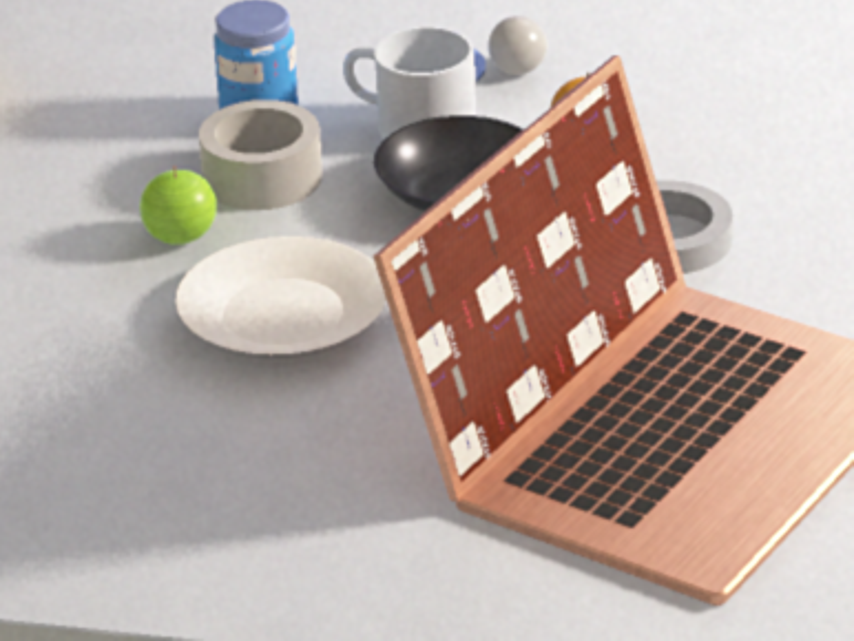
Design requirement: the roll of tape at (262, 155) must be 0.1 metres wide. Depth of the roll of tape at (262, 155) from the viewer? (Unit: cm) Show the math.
Physical size: about 9.9 cm
Opposite edges: (202, 158), (319, 151)
Size in pixels = sqrt((319 - 202)^2 + (158 - 151)^2) = 117 px
Focal length: about 3590 px
Distance from the camera = focal length * physical size / size in pixels = 3590 * 9.9 / 117 = 303.8 cm
